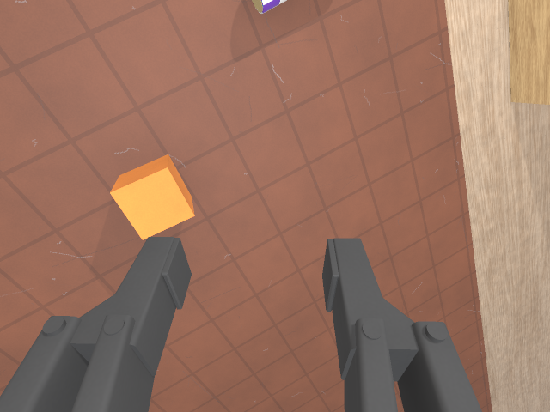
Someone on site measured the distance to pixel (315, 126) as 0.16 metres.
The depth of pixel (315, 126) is 0.16 metres.
